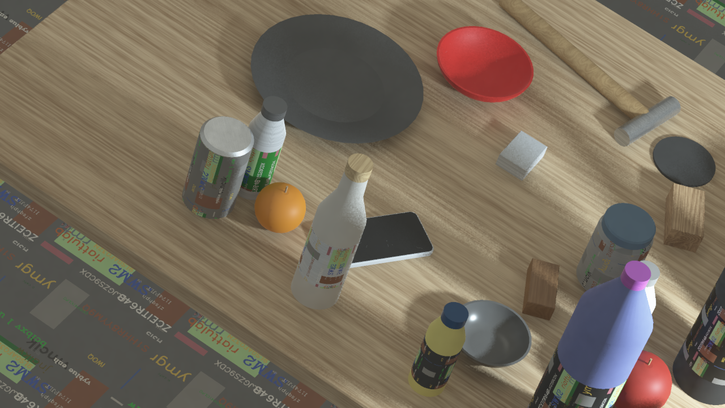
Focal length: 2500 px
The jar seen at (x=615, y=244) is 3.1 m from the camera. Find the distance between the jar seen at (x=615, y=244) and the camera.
That's 3.1 m.

